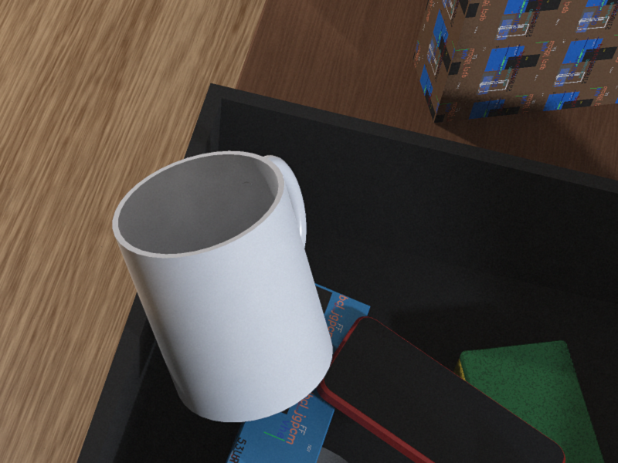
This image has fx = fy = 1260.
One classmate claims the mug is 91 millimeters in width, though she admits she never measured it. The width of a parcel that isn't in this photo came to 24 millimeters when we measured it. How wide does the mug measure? About 87 millimeters.
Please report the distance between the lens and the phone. 704 millimeters.
